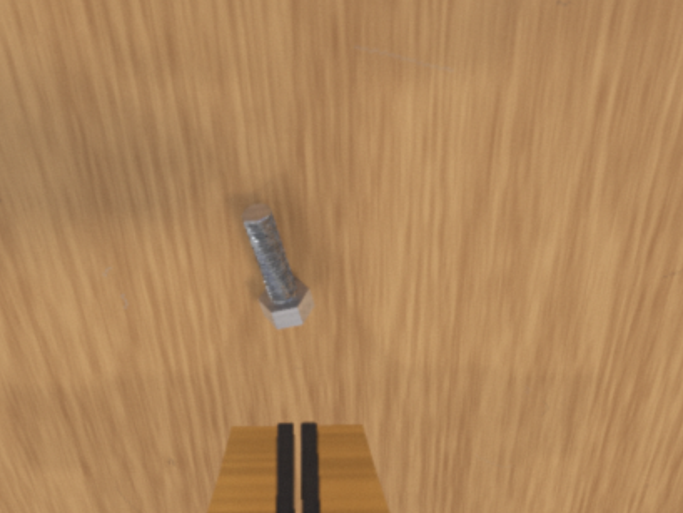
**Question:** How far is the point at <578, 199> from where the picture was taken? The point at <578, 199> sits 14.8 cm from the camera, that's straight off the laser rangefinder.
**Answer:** 14.8 cm.

